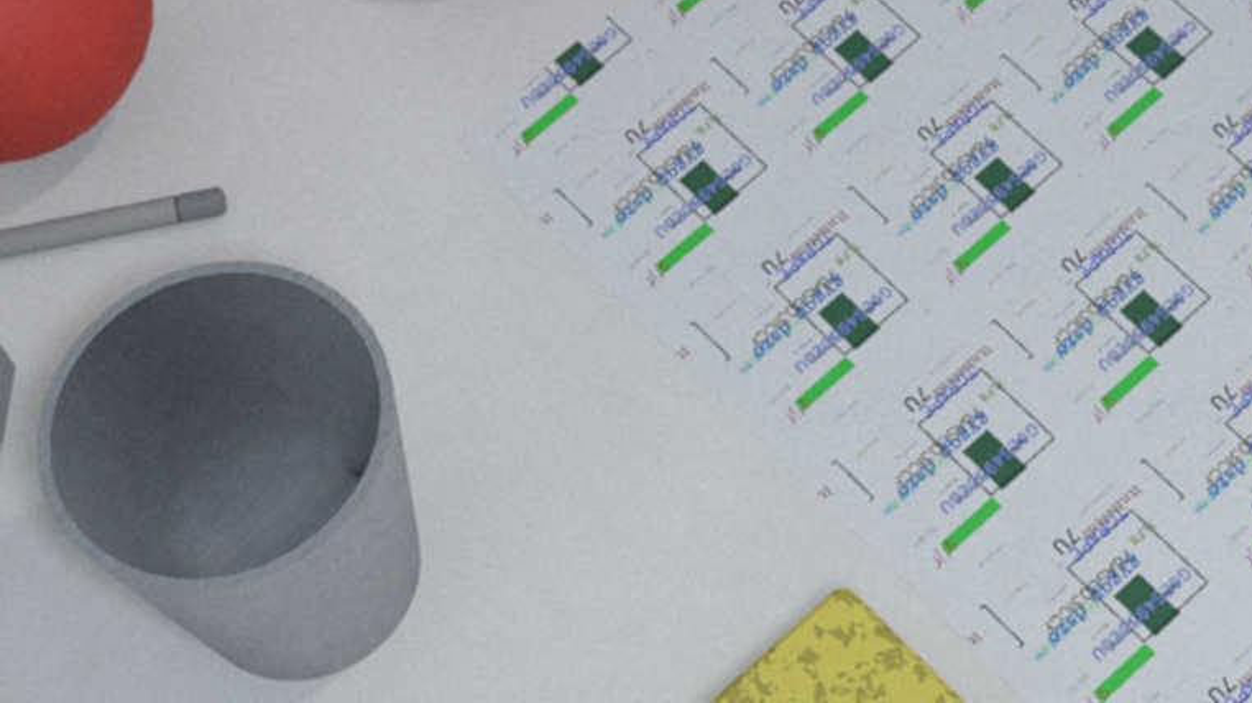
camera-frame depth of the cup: 99 cm.
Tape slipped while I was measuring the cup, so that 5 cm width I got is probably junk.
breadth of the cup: 10 cm.
